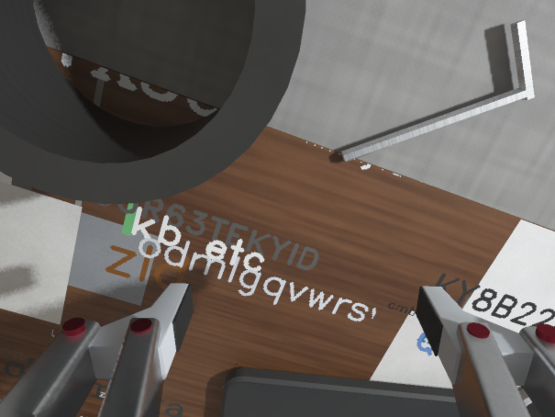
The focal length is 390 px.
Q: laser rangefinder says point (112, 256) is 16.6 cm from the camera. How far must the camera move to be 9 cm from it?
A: 7.6 cm
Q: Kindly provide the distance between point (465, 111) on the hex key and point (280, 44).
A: 8.2 cm
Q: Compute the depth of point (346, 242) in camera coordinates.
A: 16.3 cm
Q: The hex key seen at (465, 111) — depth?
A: 13.8 cm
